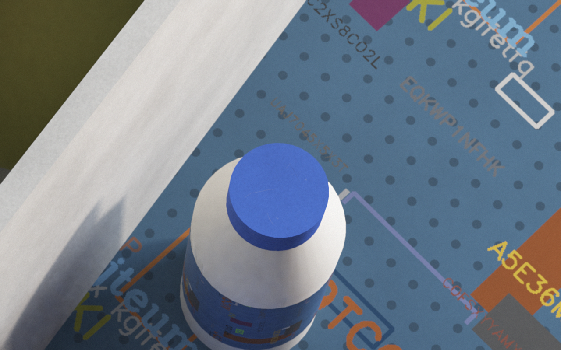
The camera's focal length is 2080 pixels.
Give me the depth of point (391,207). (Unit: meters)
Roughly 0.74 m.
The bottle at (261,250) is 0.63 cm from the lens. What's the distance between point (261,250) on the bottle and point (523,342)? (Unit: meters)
Around 0.138 m, point to point.
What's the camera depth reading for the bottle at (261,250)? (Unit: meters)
It looks closer to 0.63 m, so I'd double-check that 0.63 cm.
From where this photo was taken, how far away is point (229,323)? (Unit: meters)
The camera is 0.678 m from point (229,323).
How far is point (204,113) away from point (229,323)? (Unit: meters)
It's about 0.079 m.
